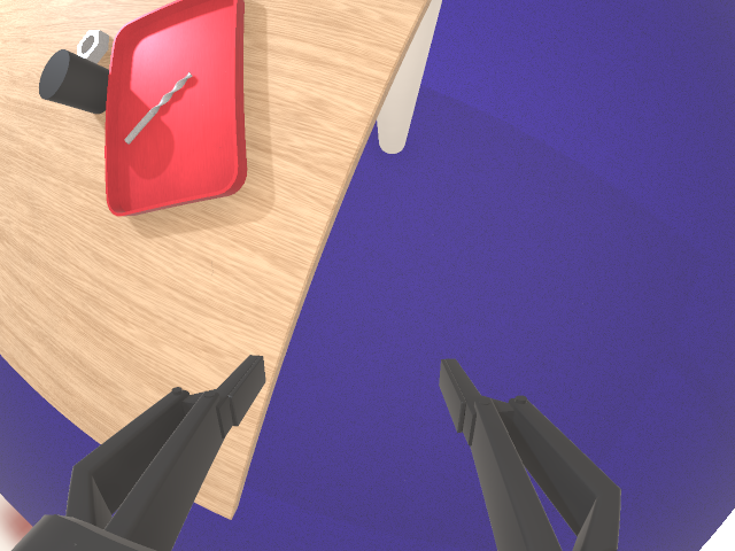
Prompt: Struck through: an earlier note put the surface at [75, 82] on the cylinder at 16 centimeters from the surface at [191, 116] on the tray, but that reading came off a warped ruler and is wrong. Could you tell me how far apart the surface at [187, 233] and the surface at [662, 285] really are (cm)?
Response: 167.9

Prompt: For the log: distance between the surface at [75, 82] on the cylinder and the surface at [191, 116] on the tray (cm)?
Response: 13.6

